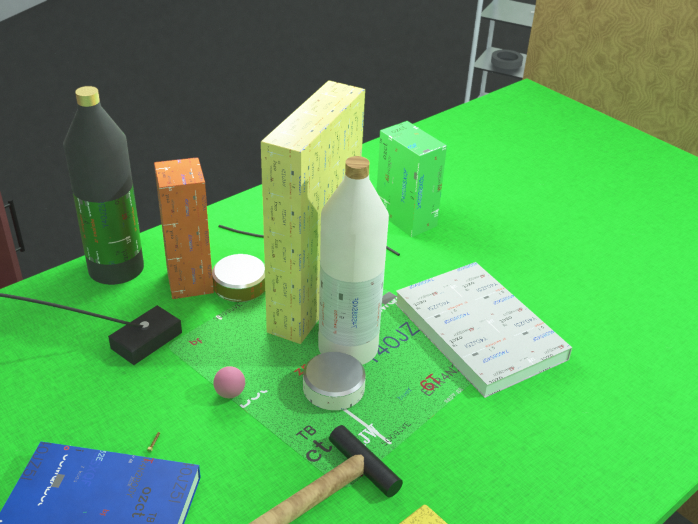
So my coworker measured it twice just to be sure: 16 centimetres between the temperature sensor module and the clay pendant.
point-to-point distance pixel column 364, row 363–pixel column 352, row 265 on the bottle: 18.3 centimetres
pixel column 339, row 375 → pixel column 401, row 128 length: 48.5 centimetres
